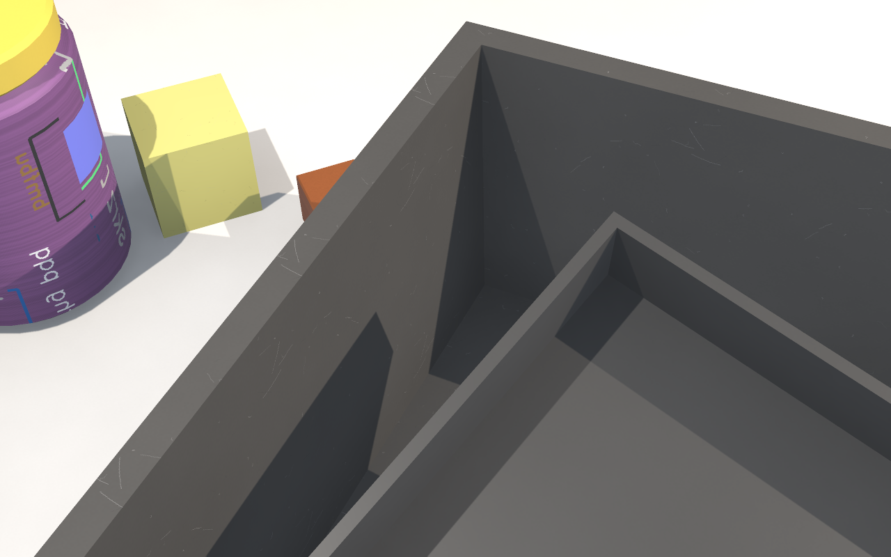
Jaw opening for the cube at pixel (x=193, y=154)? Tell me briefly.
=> About 46 millimetres.
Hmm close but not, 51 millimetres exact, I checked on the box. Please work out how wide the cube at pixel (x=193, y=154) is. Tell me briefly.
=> 51 millimetres
